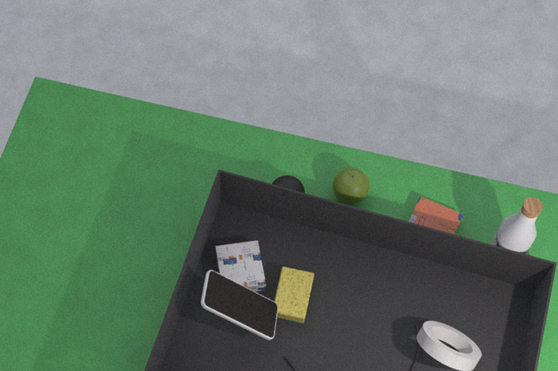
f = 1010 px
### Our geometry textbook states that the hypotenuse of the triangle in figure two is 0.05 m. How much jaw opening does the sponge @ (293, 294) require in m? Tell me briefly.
Around 0.06 m across.

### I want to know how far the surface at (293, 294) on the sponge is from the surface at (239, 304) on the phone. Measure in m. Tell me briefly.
It comes to 0.12 m.

